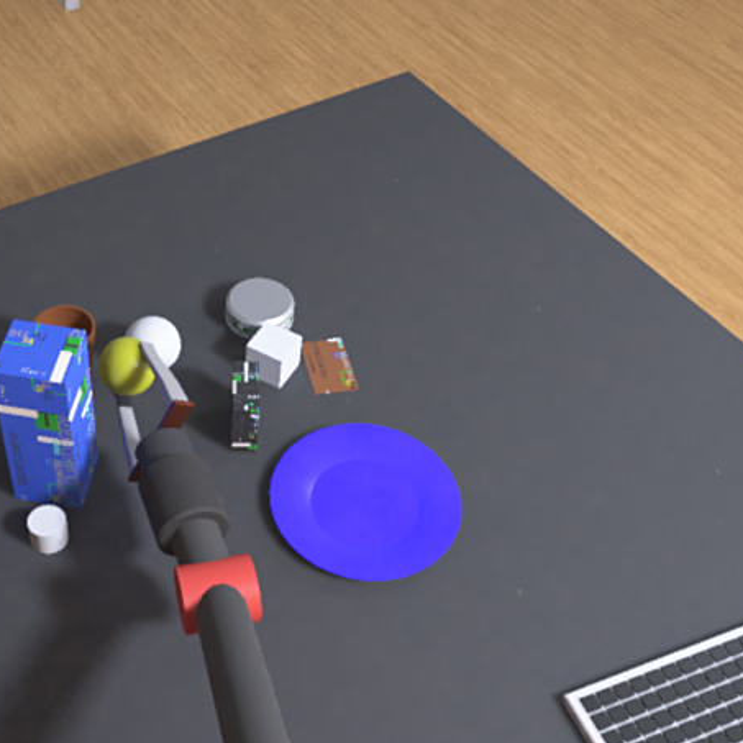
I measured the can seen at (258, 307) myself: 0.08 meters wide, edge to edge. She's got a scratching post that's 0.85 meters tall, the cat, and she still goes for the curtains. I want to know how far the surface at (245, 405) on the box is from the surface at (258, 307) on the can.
Approximately 0.2 meters.
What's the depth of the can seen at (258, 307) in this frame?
Approximately 1.34 meters.
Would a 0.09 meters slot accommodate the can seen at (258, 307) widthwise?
Yes.
